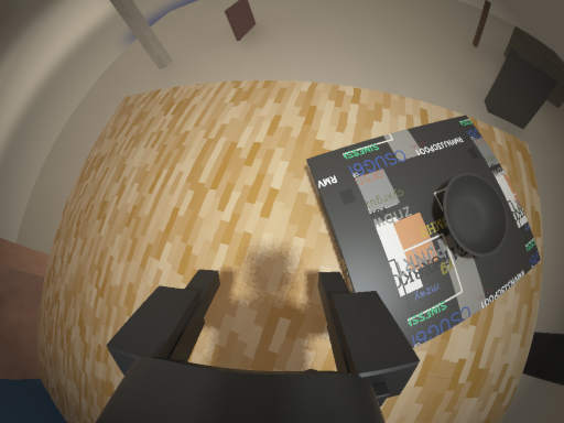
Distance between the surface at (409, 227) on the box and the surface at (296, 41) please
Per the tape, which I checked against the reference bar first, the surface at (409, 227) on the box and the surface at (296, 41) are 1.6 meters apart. 1.6 meters
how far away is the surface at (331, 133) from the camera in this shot about 0.247 meters
